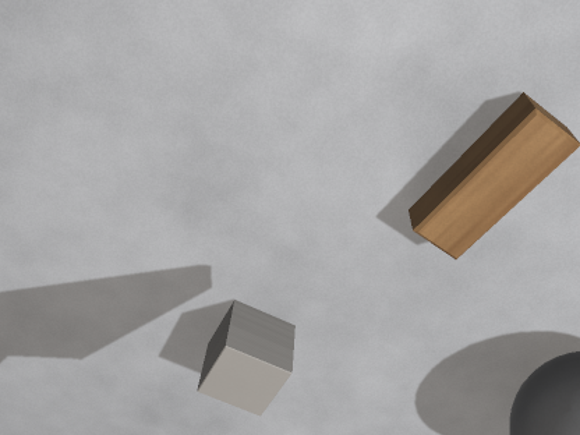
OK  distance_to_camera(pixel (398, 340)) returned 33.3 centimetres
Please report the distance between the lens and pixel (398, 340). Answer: 33.3 centimetres
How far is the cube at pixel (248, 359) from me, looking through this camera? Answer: 29.7 centimetres
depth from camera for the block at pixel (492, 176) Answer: 25.7 centimetres
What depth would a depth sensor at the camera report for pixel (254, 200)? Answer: 29.3 centimetres
